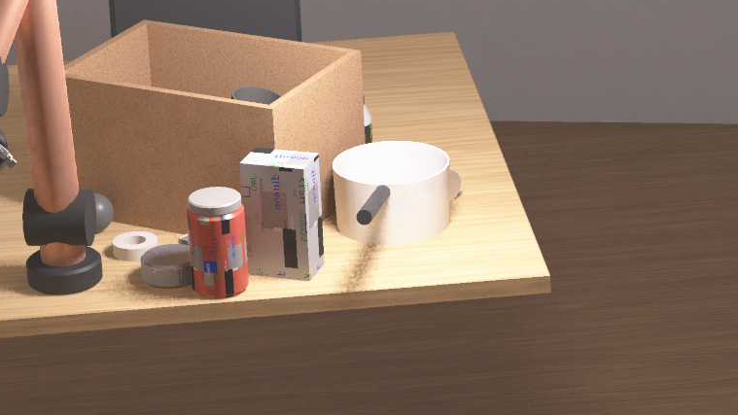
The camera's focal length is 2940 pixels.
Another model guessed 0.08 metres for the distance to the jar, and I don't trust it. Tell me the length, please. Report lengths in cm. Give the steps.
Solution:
Distance from the camera ≈ 407.6 cm
Edge pixels: (213, 187), (221, 297)
Size in the image = √((221 − 213)² + (297 − 187)²) = 110 px
Real size = distance from the camera × size in the image / focal length = 407.6 × 110 / 2940 = 15.3 cm
